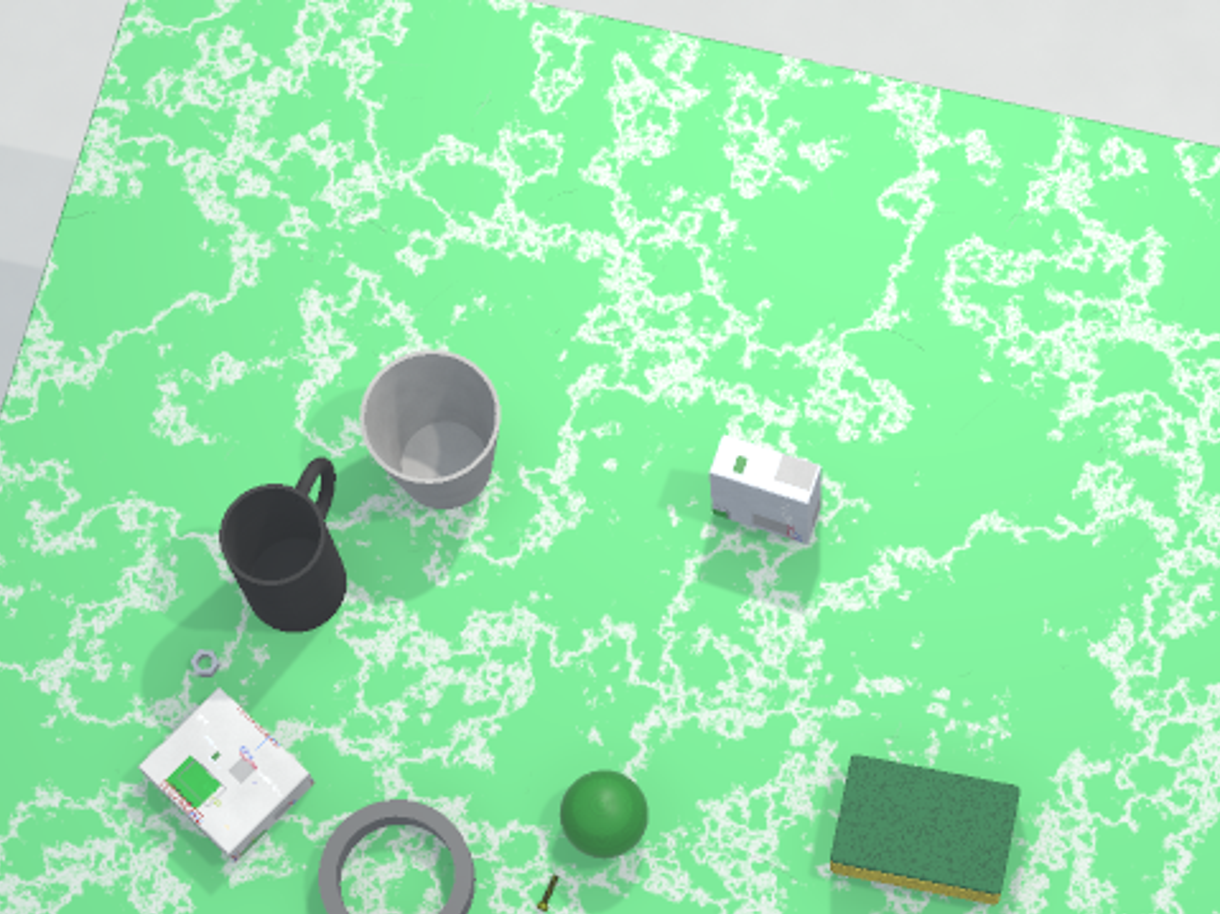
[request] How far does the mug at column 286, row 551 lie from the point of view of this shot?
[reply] 2.41 m
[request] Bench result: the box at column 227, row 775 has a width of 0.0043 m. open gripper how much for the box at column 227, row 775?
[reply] I think there's been a mix-up: it looks like 0.09 m, not 0.0043 m.
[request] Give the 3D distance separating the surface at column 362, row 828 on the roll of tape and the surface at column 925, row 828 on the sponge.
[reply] 0.36 m
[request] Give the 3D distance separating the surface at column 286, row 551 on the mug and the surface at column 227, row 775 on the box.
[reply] 0.16 m
